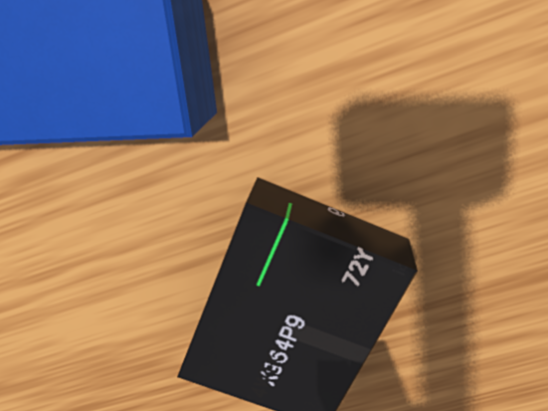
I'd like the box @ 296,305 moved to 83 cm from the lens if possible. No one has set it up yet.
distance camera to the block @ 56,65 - 11.9 cm.
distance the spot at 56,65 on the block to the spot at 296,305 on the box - 8.5 cm.
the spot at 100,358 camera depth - 18.9 cm.
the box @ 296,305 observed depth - 14.5 cm.
